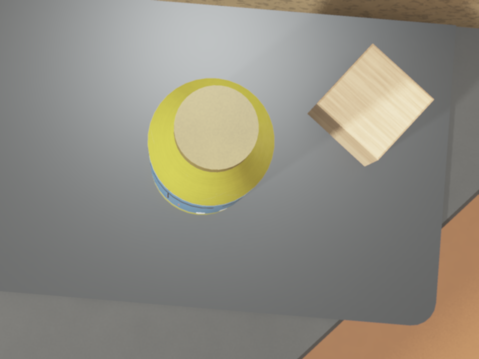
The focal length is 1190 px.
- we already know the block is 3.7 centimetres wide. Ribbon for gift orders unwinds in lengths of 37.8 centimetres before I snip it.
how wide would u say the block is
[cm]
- 3.7 centimeters
